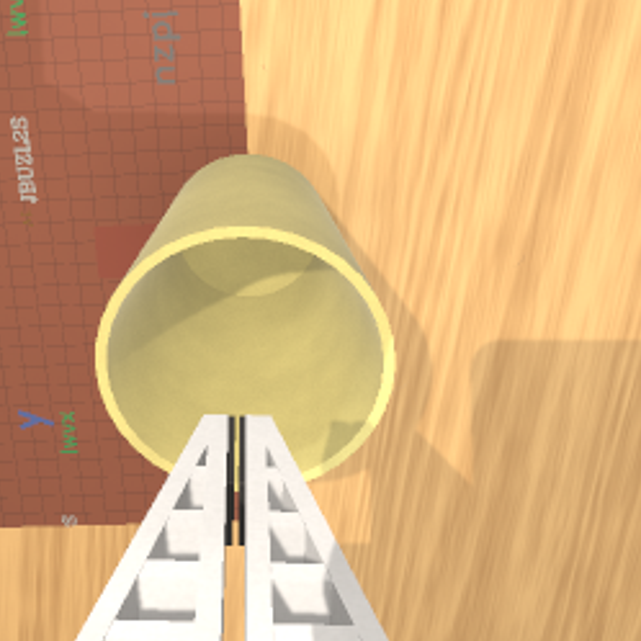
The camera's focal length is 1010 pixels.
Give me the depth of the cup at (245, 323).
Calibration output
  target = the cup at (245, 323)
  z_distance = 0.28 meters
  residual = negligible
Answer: 0.28 meters
